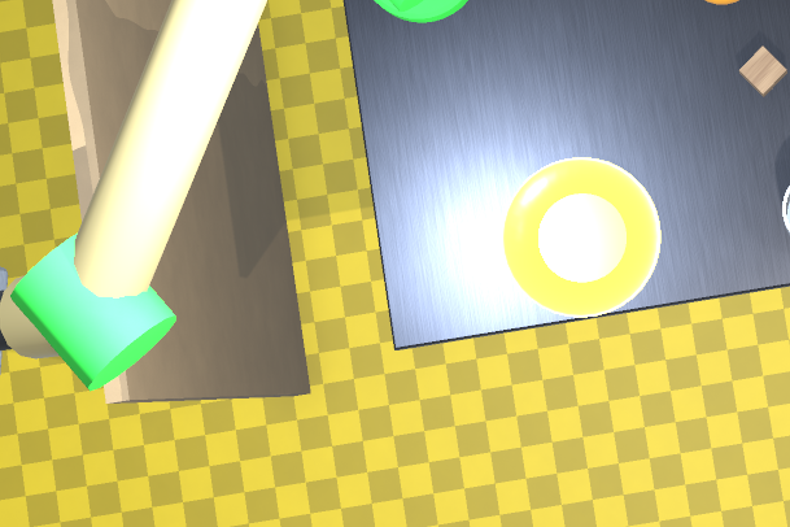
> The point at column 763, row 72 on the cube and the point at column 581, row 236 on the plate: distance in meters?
approx. 0.22m
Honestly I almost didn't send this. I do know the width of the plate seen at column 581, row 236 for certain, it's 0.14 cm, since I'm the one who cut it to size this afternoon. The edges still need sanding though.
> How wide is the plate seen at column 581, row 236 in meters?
About 0.14m, going by the photo. Is 0.14 cm a typo?
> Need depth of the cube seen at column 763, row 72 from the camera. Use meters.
approx. 2.6m
